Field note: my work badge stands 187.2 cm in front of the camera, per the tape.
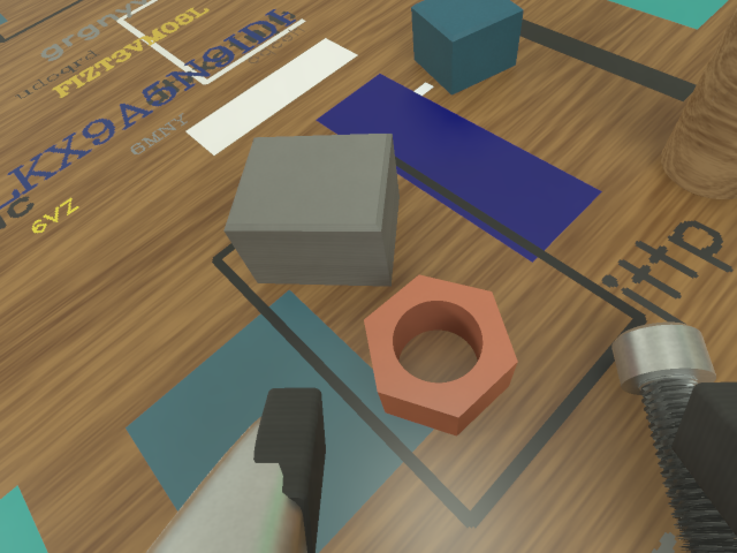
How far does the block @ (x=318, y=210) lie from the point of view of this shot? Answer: 12.1 cm
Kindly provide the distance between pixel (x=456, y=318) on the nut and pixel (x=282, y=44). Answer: 16.1 cm
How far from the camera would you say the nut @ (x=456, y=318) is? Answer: 12.1 cm
